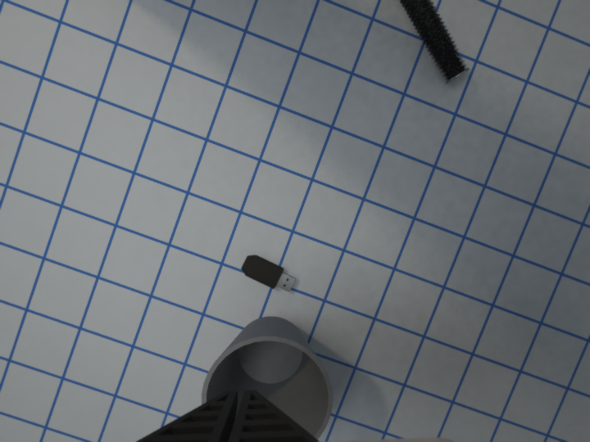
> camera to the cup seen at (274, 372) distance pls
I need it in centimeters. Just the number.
33.8
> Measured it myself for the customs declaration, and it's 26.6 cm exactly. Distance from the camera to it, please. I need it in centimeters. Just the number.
26.6
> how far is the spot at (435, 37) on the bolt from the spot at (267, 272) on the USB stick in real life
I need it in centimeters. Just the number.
17.1
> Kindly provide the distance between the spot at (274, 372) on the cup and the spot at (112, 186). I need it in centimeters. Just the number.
15.6
